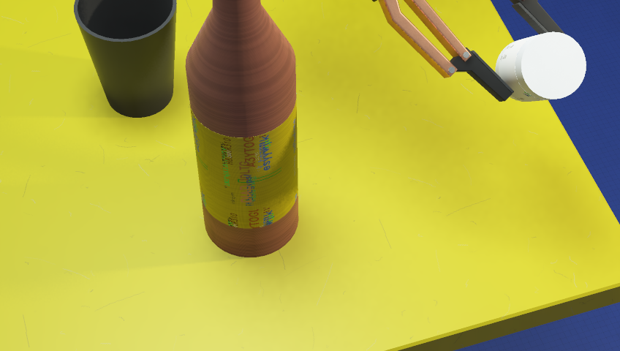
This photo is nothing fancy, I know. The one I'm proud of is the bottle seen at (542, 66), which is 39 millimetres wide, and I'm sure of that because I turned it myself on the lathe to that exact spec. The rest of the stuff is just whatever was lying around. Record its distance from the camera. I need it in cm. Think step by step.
True size ≈ 3.9 cm (as stated)
Endpoints: (533, 36), (549, 99)
Size in the image = √((549 − 533)² + (99 − 36)²) = 65 px
Focal length ≈ 1260 px
Depth = focal length × true size / size in the image = 1260 × 3.9 / 65 = 75.6 cm
